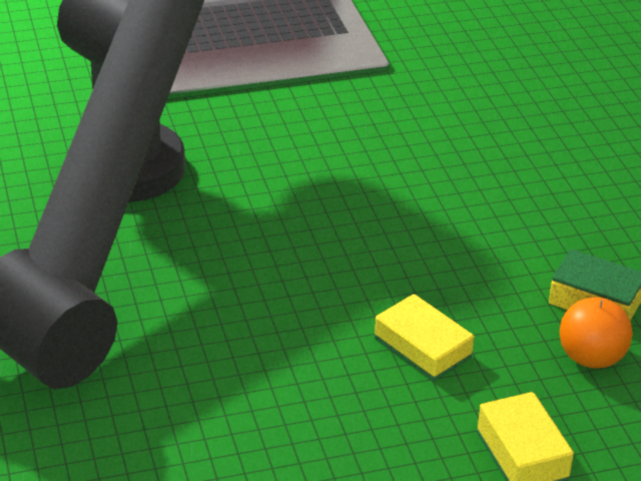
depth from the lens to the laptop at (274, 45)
roughly 2.17 m
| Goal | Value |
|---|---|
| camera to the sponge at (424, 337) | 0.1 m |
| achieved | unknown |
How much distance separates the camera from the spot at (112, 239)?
roughly 1.66 m
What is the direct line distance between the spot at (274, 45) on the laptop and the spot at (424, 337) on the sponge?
roughly 0.64 m
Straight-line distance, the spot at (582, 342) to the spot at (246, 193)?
roughly 0.47 m
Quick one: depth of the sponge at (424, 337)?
roughly 1.68 m
